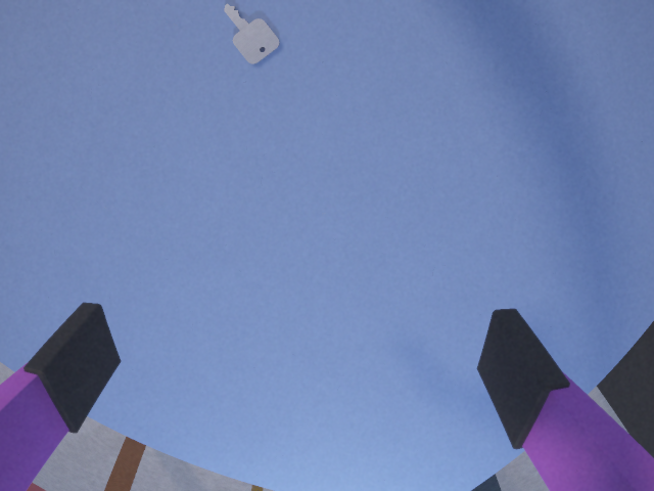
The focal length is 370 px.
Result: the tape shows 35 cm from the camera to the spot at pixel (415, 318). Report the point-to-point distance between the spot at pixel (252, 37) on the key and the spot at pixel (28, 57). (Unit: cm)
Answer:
22.4 cm.
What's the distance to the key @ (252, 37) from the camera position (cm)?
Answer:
23.8 cm.
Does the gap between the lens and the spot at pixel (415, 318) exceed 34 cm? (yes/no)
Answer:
Yes.
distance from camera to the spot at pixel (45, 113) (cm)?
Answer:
25.5 cm.
